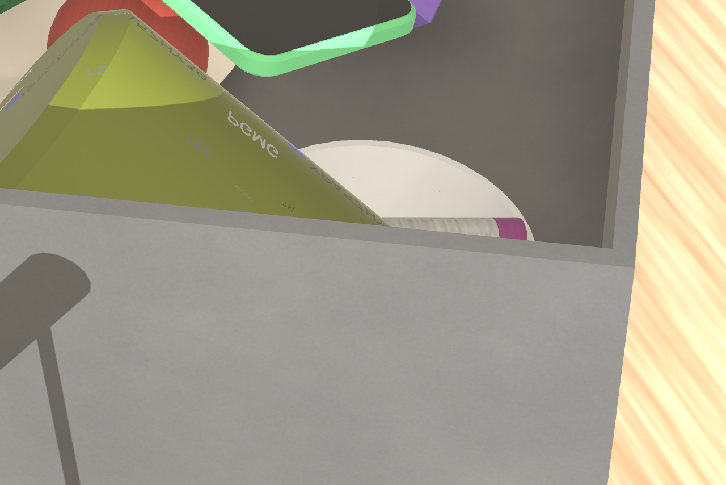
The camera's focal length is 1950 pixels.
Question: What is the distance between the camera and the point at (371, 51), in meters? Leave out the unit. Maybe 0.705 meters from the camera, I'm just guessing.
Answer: 0.768

